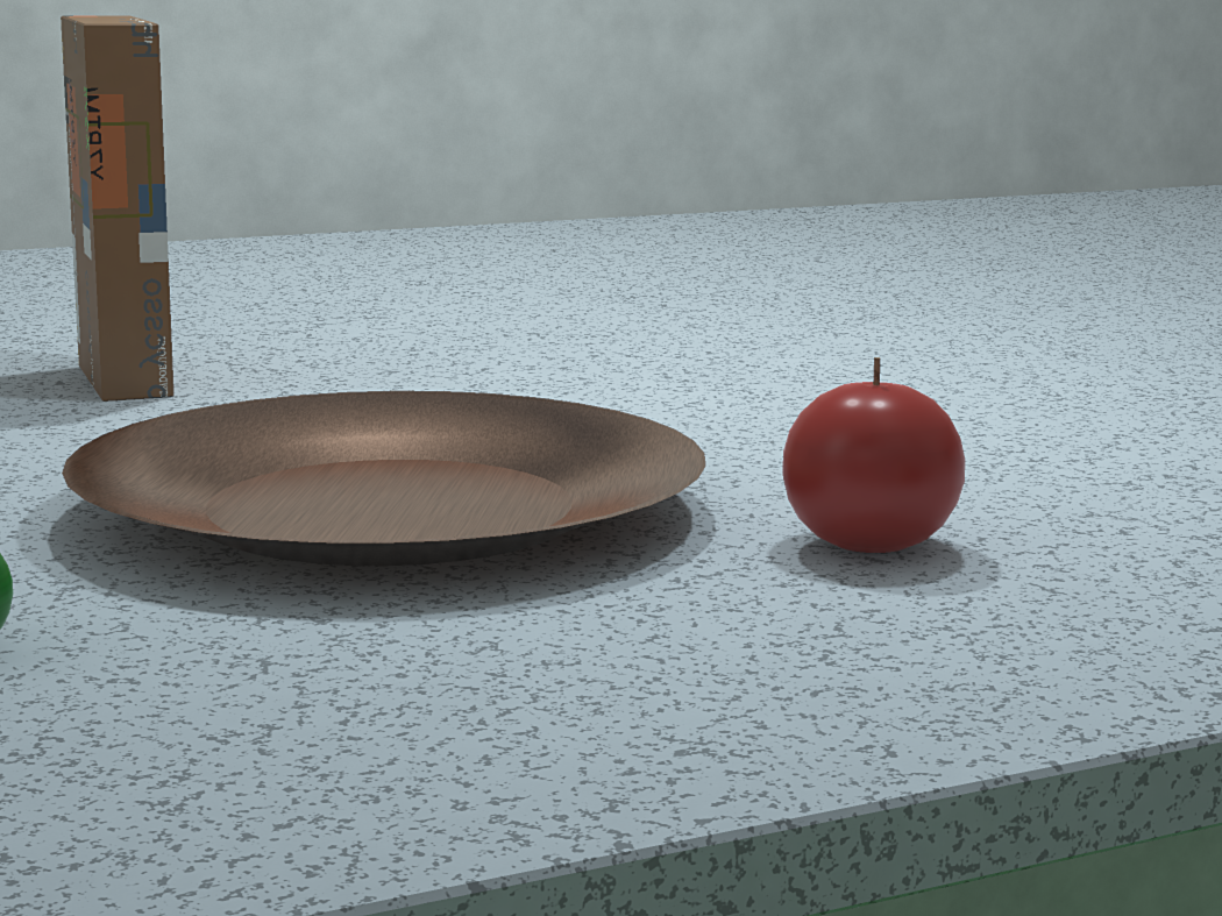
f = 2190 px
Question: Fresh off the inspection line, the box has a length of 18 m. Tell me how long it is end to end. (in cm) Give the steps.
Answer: 18 m can't be right, so I'll go by the picture.
Depth ≈ 105.1 cm
Opposite edges: (109, 15), (129, 399)
Size in the image = √((129 − 109)² + (399 − 15)²) = 385 px
True size = depth × size in the image / focal length = 105.1 × 385 / 2190 = 18.5 cm
